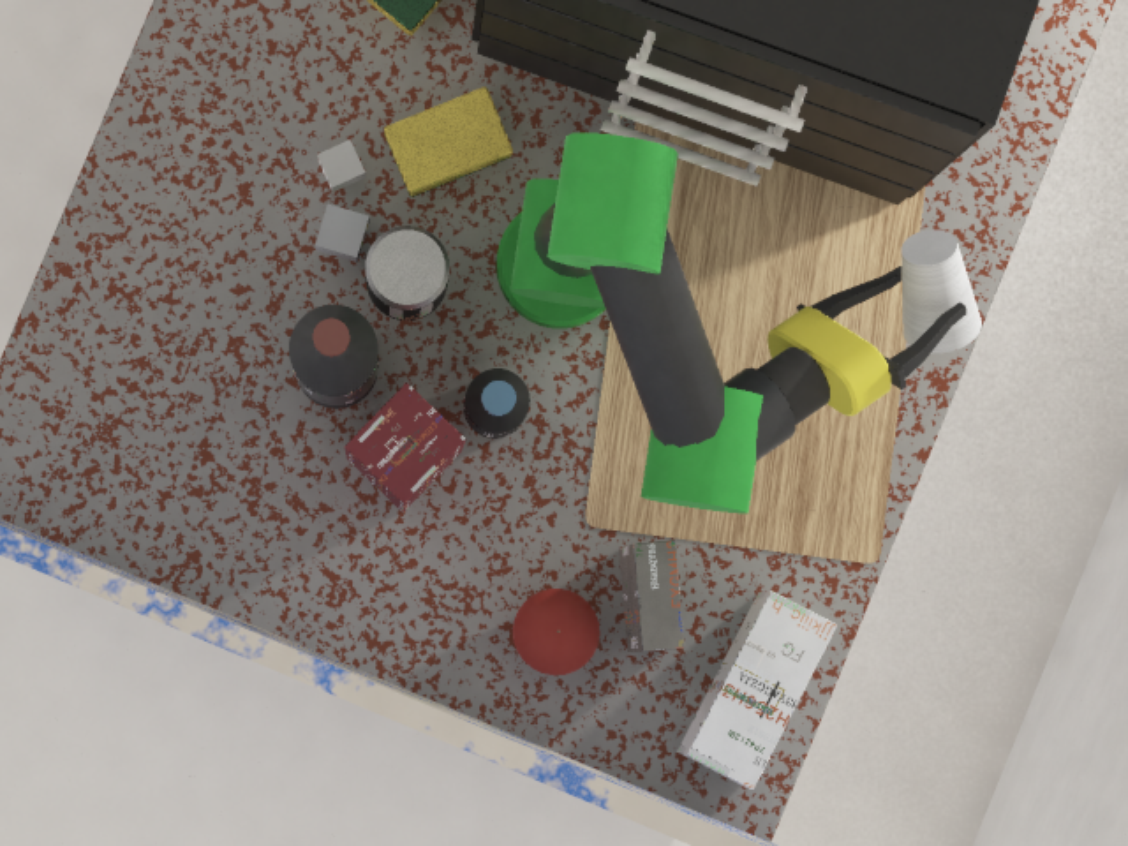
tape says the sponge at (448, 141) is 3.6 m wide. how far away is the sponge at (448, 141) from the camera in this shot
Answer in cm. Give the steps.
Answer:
3.6 m can't be right, so I'll go by the picture.
True size ~ 6.5 cm
Opposite edges: (434, 108), (462, 175)
Size in pixels = sqrt((462 - 434)**2 + (175 - 108)**2) = 73 px
Focal length ~ 3450 px
Depth = focal length * true size / size in pixels = 3450 * 6.5 / 73 = 307.2 cm
